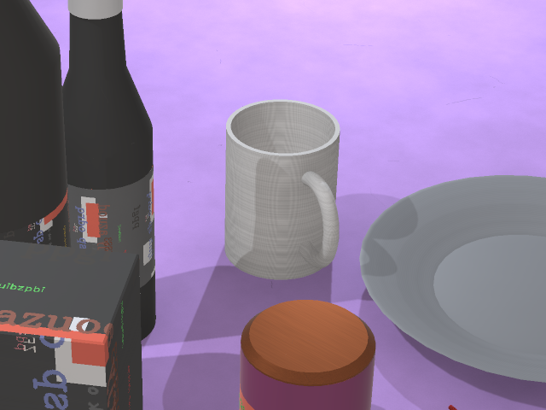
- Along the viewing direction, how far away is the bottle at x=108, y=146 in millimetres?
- ~832 millimeters
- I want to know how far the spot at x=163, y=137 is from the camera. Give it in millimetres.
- ~1125 millimeters
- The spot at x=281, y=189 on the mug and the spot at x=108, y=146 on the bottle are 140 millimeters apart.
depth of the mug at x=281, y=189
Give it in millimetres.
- ~909 millimeters
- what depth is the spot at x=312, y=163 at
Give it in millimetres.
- ~905 millimeters
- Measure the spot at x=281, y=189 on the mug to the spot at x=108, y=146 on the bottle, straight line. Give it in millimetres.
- 140 millimeters
